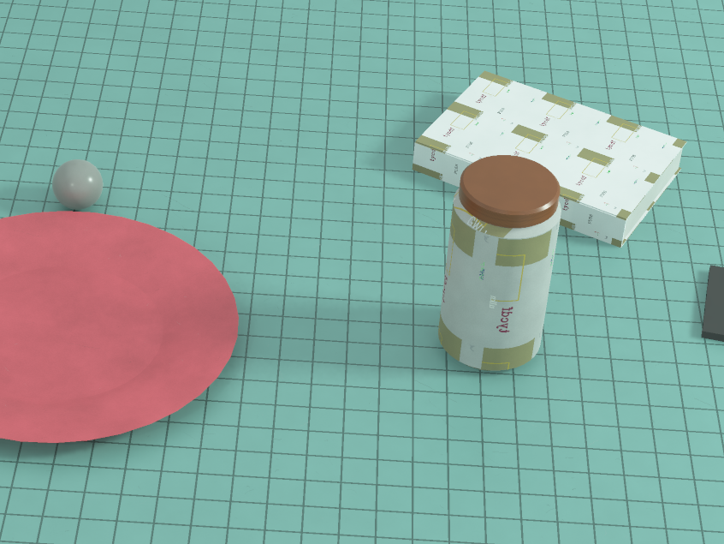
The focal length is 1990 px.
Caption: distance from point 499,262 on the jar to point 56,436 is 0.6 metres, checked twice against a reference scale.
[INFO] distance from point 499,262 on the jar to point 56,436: 0.6 metres
